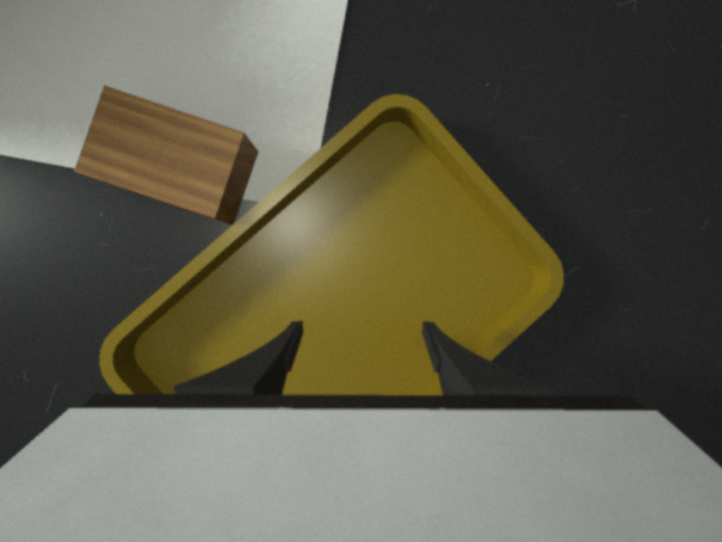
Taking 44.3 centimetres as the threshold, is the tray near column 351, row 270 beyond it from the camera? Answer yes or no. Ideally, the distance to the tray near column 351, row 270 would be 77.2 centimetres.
No.
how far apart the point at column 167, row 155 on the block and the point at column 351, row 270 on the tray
About 9 centimetres.
